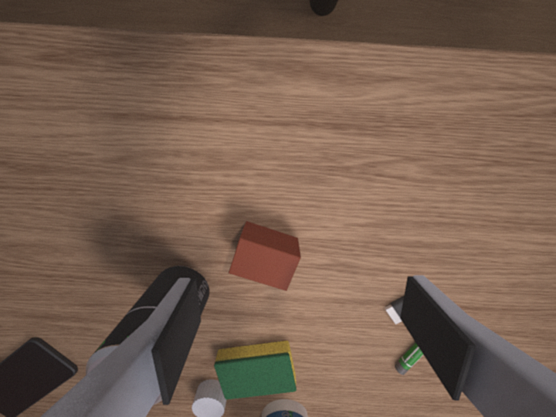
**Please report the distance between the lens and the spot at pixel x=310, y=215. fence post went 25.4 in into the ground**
10.9 in.

